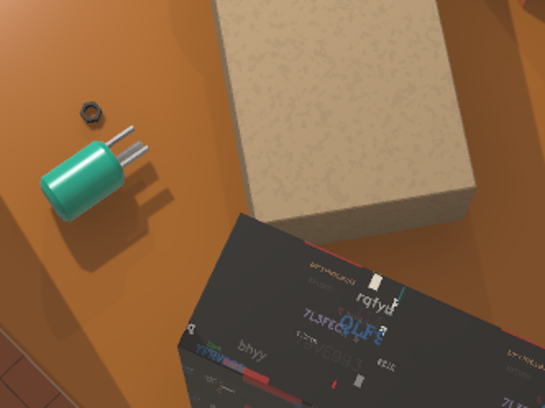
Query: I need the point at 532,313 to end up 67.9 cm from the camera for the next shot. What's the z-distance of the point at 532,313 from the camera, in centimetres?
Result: 94.4 cm from the camera.
